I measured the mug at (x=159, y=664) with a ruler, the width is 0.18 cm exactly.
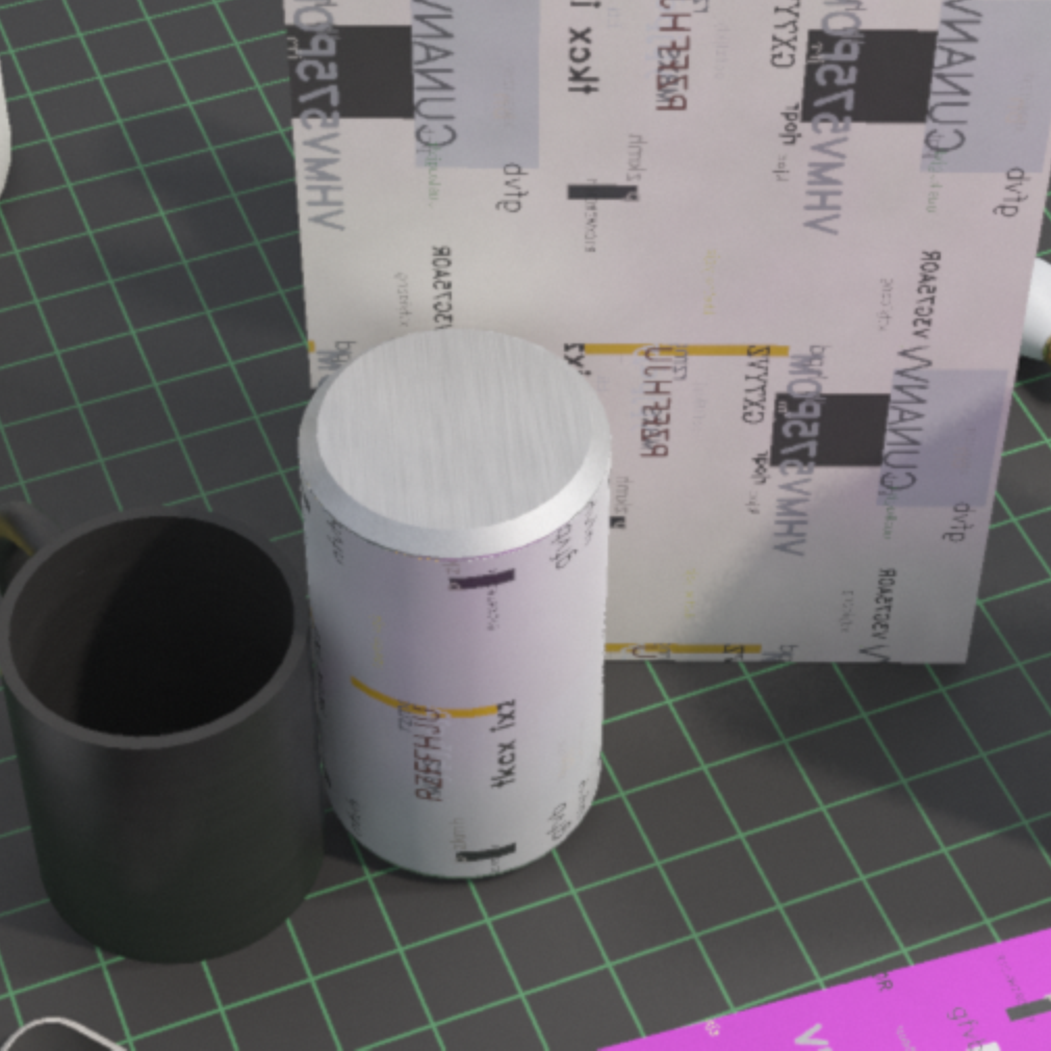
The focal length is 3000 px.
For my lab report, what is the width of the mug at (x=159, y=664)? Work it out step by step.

0.18 cm can't be right, so I'll go by the picture.
Depth ≈ 64.7 cm
Edges: (12, 738), (315, 715)
Size in pixels = √((315 - 12)² + (738 - 715)²) = 304 px
Physical size = depth · size in pixels / focal length = 64.7 · 304 / 3000 = 6.6 cm
